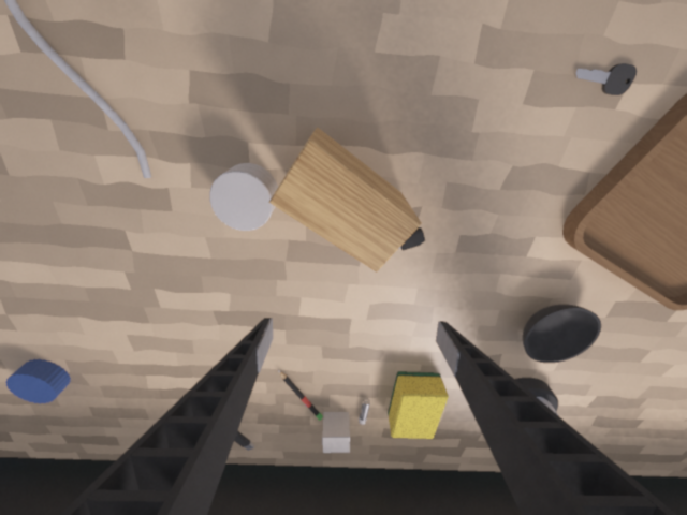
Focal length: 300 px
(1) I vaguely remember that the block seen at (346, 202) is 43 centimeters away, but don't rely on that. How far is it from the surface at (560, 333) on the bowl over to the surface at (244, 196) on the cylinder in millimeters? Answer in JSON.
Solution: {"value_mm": 373}
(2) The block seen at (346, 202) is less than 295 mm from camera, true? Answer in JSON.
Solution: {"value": true}
